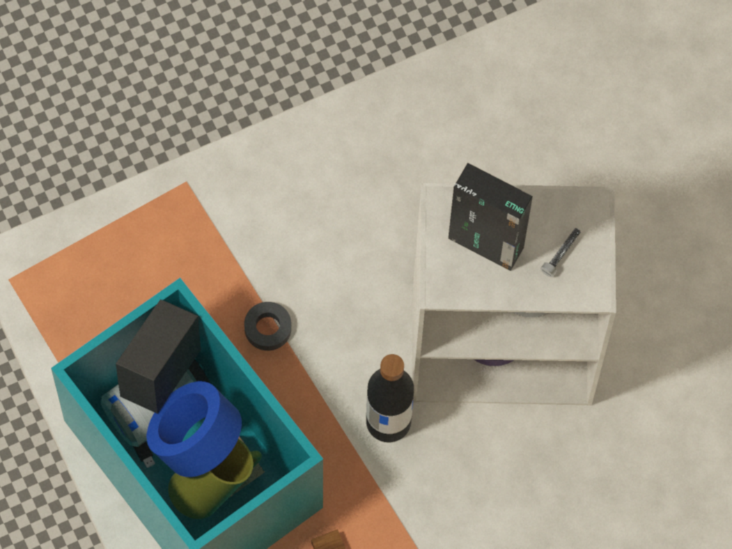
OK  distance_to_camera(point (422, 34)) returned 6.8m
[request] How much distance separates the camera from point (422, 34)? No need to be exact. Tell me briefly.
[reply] Based on your figure, 6.8m.
